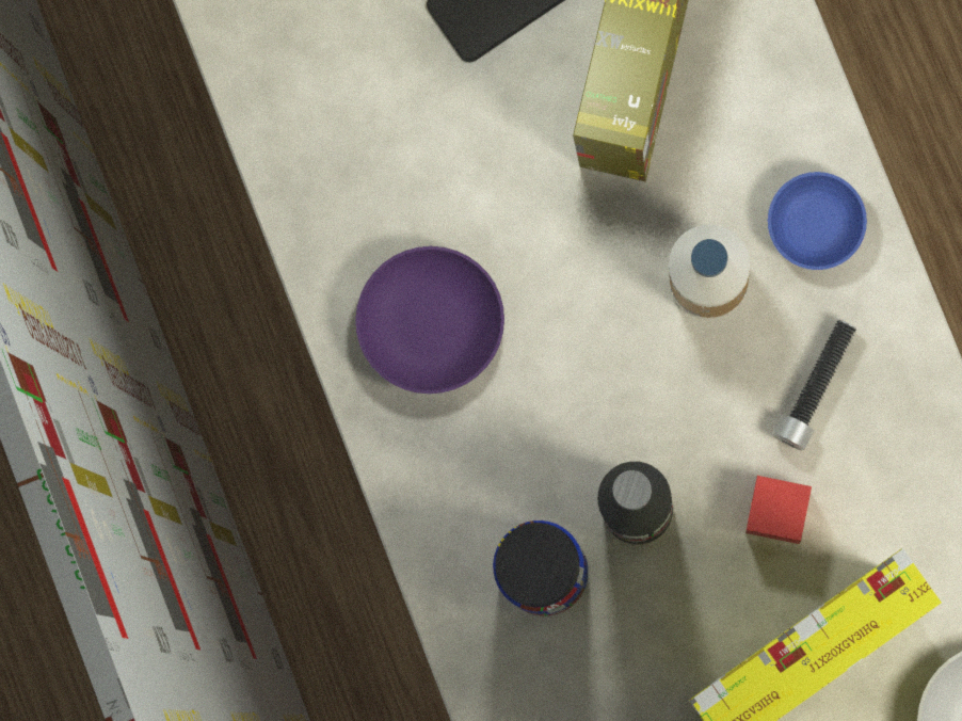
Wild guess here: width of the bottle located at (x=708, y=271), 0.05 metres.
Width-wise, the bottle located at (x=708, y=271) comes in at 0.07 metres.
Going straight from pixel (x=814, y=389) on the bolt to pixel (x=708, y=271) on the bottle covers 0.17 metres.
